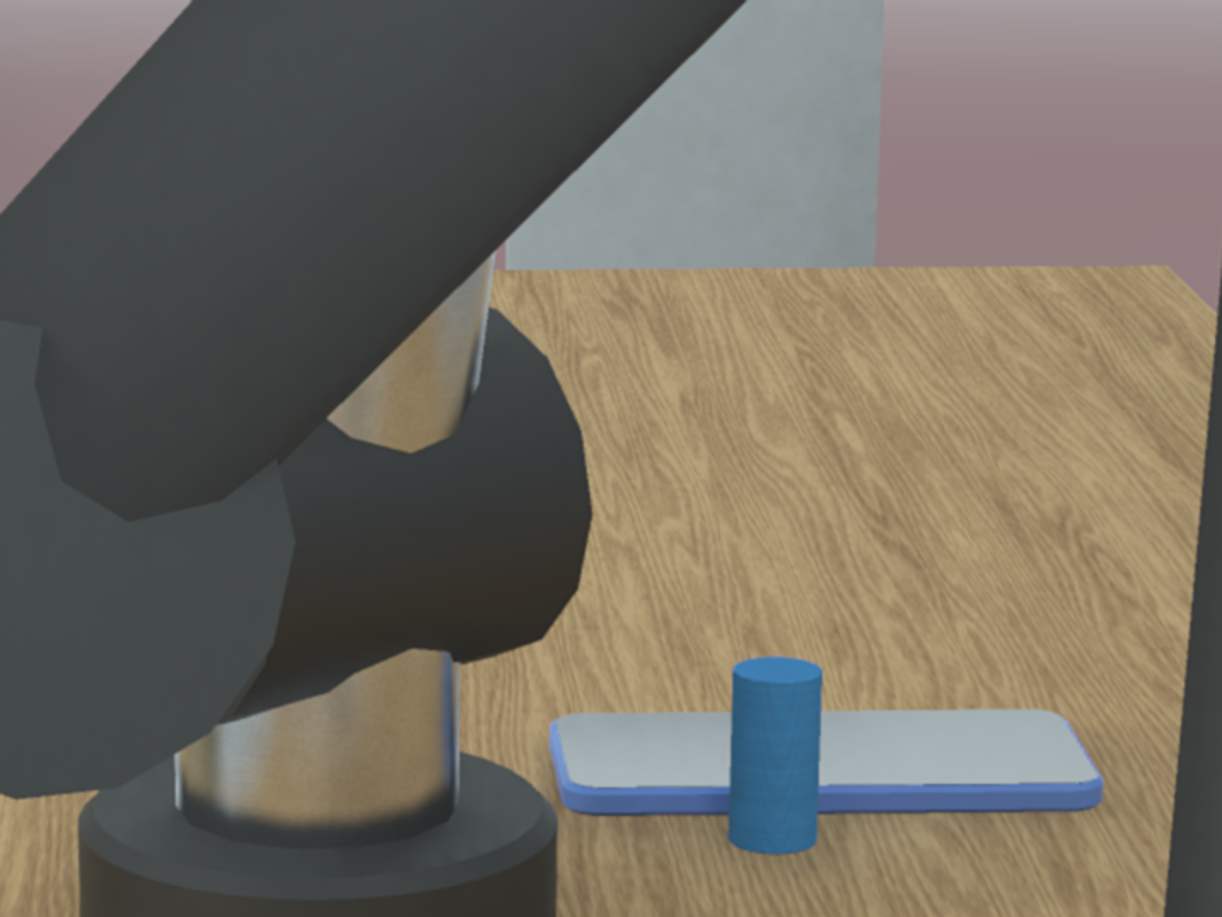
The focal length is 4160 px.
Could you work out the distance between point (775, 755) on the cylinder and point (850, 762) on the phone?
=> Approx. 2.5 inches.
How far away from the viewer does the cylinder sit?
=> Approx. 43.2 inches.
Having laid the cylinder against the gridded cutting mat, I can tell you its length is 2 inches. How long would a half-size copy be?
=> 1 inch.
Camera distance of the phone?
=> Approx. 44.7 inches.
